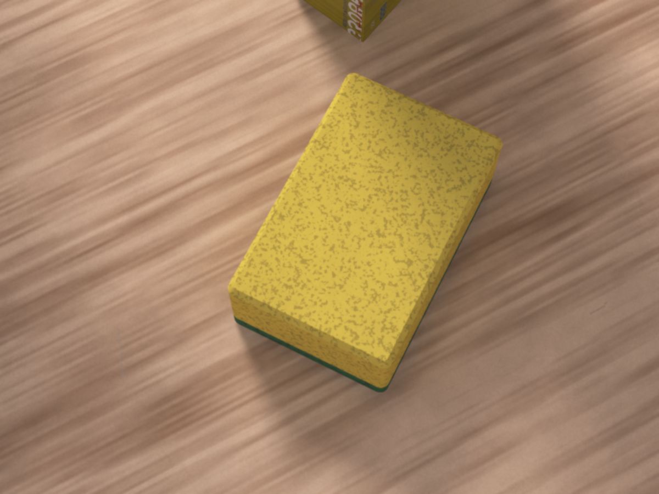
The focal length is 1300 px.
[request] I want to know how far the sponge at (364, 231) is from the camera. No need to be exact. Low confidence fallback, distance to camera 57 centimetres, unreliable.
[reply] 46 centimetres
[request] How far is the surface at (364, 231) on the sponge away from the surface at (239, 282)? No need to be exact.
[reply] 5 centimetres
